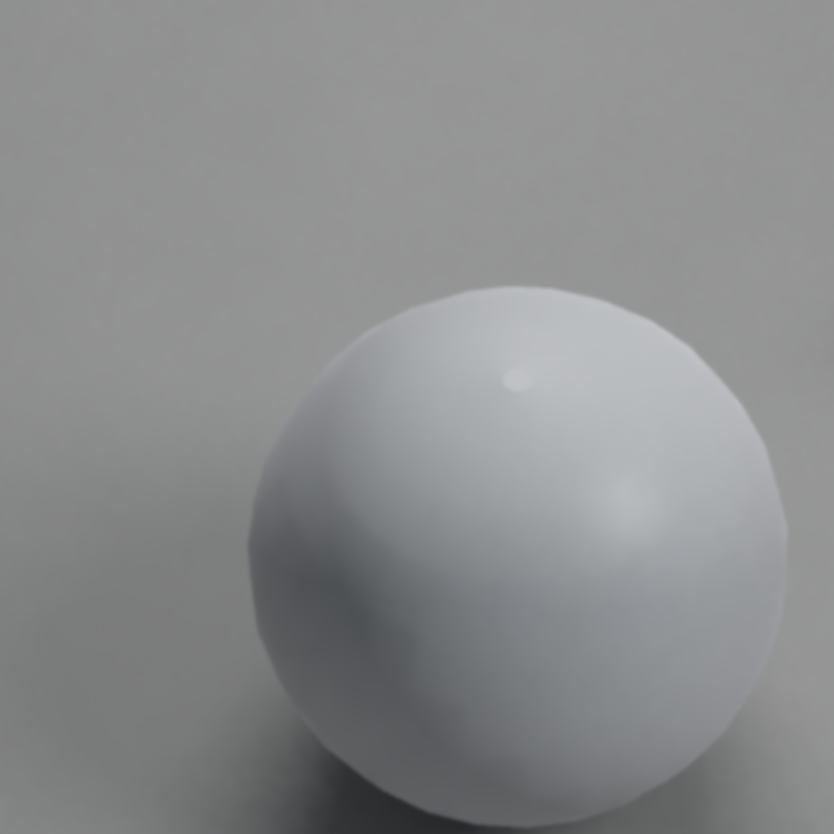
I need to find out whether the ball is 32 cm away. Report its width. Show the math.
Depth ≈ 41.0 cm
Edges: (249, 557), (785, 557)
Apparent size = 785 − 249 = 536 px
Focal length ≈ 3640 px
True size = depth × apparent size ÷ focal length = 41.0 × 536 ÷ 3640 = 6.0 cm
